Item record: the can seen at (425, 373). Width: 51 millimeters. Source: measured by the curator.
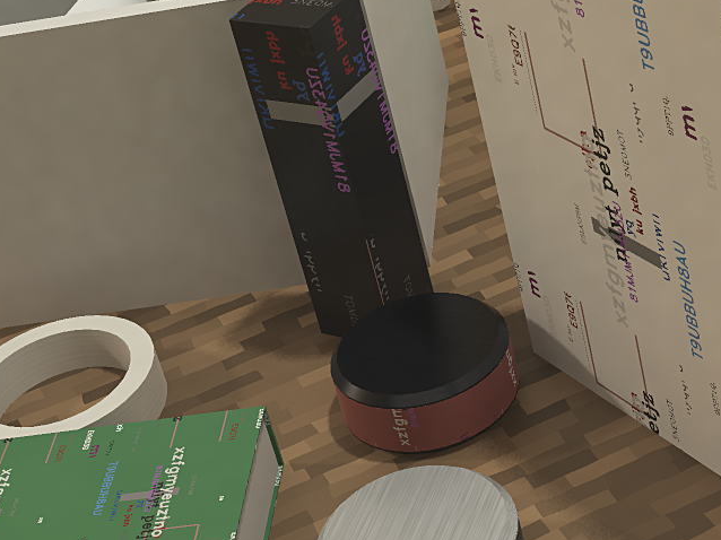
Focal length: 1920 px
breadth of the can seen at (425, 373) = 51 millimeters
